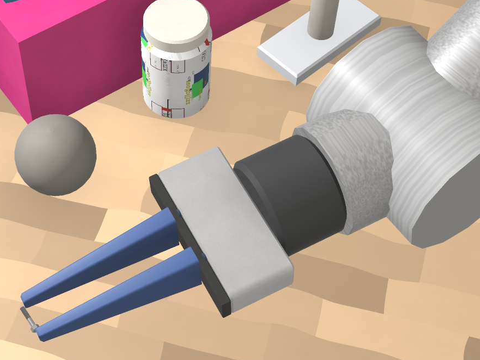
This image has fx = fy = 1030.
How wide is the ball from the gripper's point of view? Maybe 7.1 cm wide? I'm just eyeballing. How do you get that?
Depth ≈ 86.0 cm
Opposite edges: (14, 155), (96, 155)
Apparent size = 96 − 14 = 82 px
Physical size = depth × apparent size / focal length = 86.0 × 82 / 1030 = 6.8 cm
